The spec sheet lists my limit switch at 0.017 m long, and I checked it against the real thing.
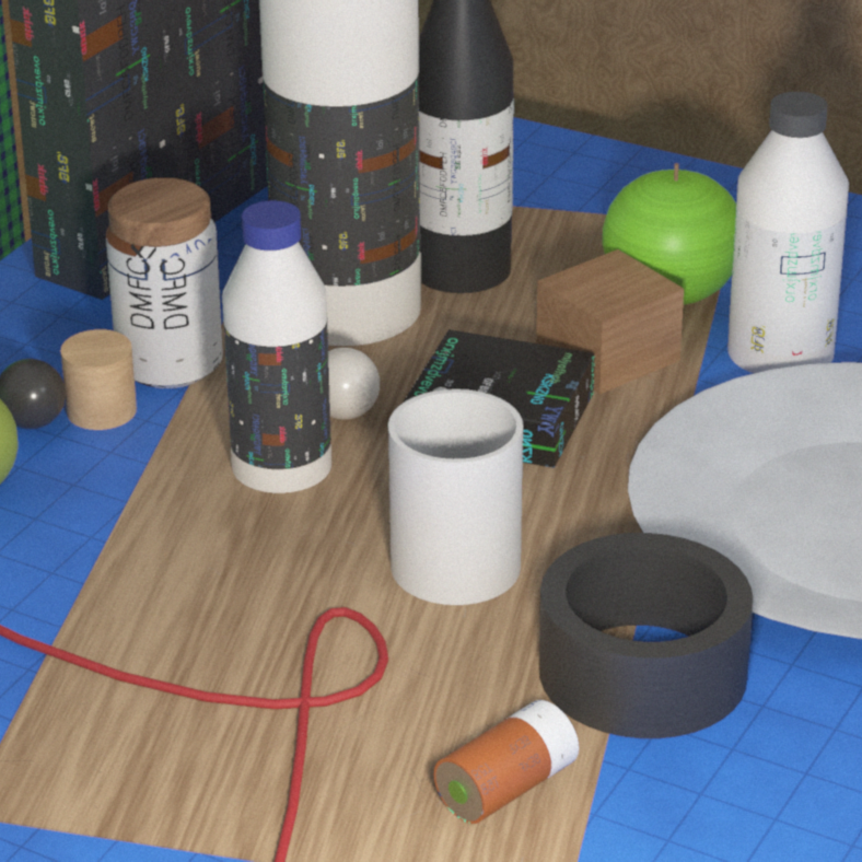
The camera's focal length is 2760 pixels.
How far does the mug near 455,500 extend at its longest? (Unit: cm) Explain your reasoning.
Depth ≈ 139.3 cm
Endpoints: (455, 389), (455, 604)
Size in pixels = 604 − 389 = 215 px
Real size = depth × size in pixels ÷ focal length = 139.3 × 215 ÷ 2760 = 10.9 cm
